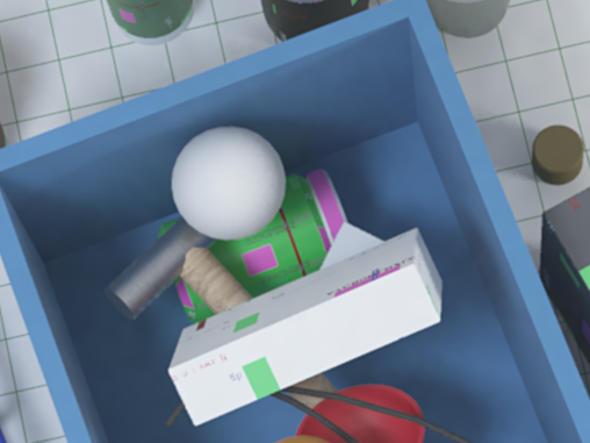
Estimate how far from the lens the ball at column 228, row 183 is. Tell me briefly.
About 1.95m from the camera.
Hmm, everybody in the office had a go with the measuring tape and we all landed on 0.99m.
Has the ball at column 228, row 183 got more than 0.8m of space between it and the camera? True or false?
true
